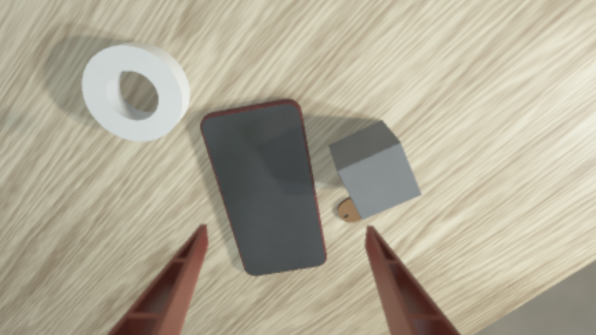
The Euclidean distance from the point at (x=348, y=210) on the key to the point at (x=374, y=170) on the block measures 6.9 cm.
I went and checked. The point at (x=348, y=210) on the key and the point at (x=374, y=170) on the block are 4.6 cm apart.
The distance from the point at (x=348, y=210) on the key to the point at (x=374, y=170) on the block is 4.6 cm.
